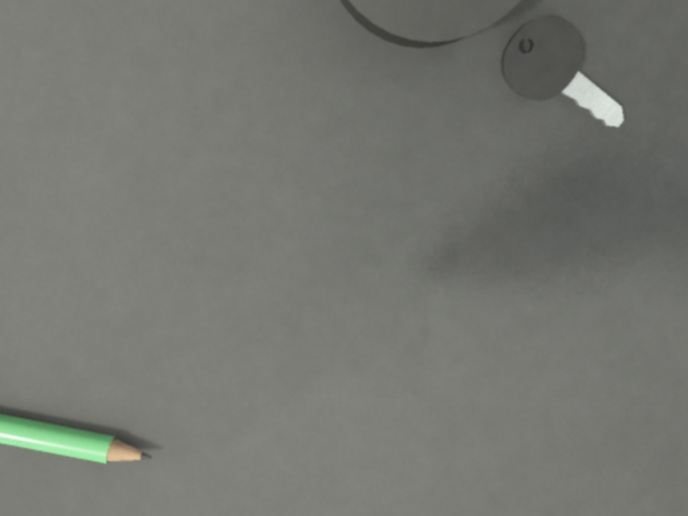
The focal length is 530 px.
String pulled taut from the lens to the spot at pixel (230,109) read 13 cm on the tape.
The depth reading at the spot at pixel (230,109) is 13 cm.
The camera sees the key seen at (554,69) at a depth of 12 cm.
